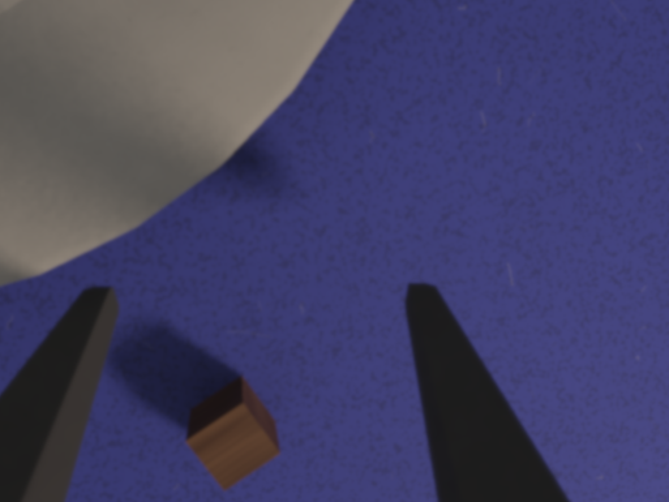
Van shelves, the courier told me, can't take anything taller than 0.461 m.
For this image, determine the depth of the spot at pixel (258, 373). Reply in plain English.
Maybe 0.151 m.
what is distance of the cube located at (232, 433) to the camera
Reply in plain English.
Looks like 0.135 m.
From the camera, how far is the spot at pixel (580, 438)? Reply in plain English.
0.175 m or so.
